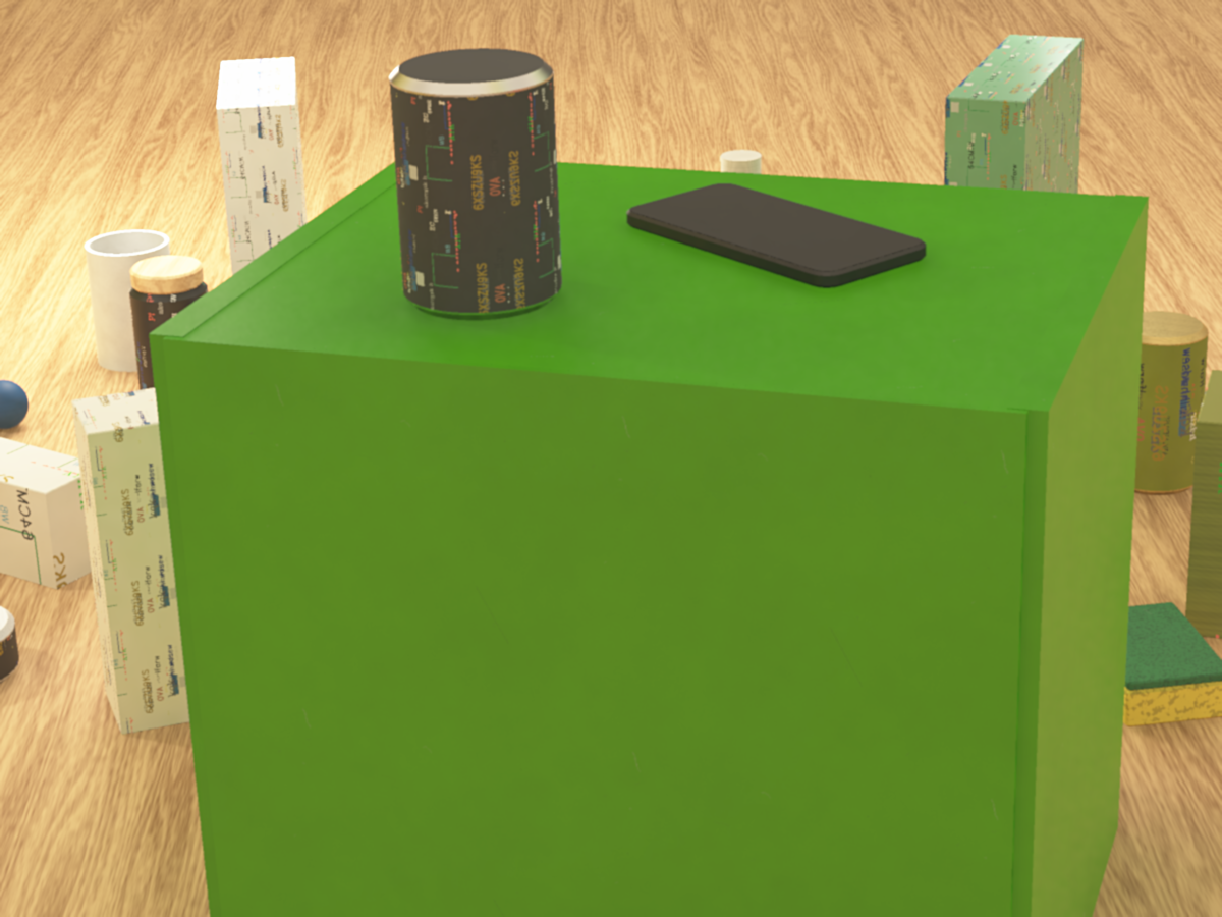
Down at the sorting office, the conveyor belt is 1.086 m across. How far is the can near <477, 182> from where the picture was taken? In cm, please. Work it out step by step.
True span ~ 12.5 cm
Endpoints: (469, 48), (484, 319)
Apparent span = sqrt((484 - 469)**2 + (319 - 48)**2) = 271 px
Focal length ~ 2610 px
Distance from the camera = focal length * true span / apparent span = 2610 * 12.5 / 271 = 120.4 cm
